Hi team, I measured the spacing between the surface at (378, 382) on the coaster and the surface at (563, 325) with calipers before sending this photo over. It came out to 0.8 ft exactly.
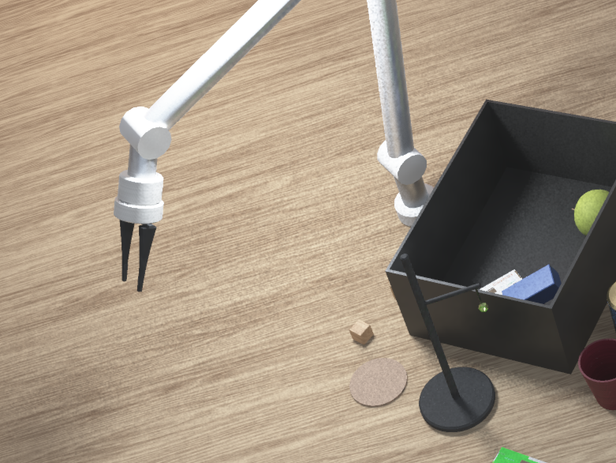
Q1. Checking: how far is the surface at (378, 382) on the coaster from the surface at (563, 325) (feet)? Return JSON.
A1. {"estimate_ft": 0.8}

